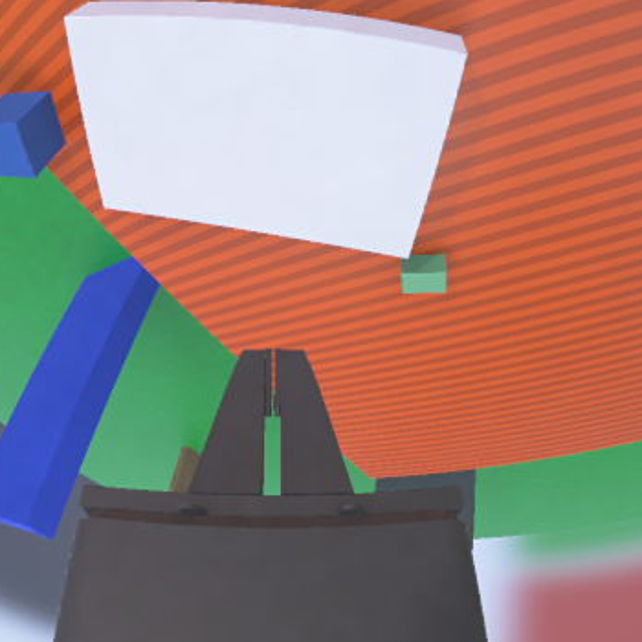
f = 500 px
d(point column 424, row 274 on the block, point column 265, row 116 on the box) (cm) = 17.6
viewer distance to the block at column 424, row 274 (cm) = 38.2
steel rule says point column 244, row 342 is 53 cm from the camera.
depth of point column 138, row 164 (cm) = 31.7
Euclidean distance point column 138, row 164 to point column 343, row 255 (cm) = 18
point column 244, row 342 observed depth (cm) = 53
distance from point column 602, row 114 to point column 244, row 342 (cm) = 40.5
